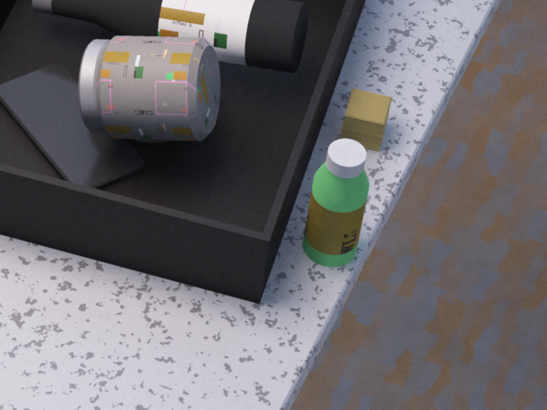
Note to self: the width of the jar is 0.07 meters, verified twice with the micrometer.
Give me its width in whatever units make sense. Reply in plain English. That's given as 0.07 meters.
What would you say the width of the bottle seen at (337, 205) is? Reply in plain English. 0.04 meters wide.
